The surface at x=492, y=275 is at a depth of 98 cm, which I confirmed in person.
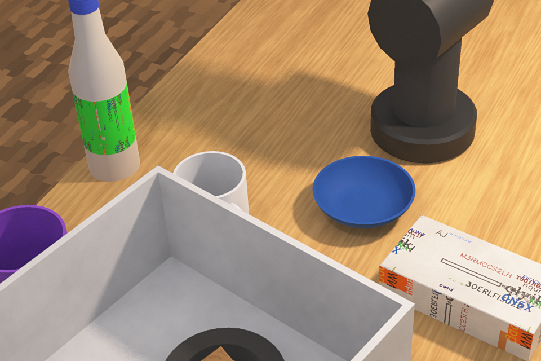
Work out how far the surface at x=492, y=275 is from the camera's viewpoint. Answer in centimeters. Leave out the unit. 98
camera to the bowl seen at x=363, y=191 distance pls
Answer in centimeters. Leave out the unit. 113
